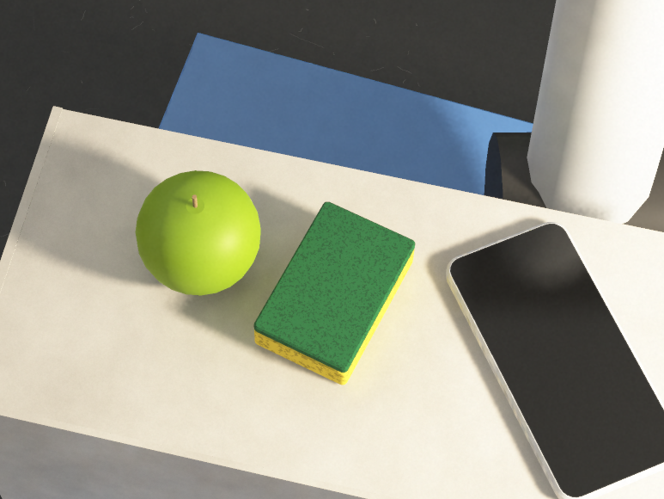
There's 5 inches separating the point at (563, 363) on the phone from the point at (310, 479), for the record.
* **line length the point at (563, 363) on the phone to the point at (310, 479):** 5 inches
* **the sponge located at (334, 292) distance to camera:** 31 inches
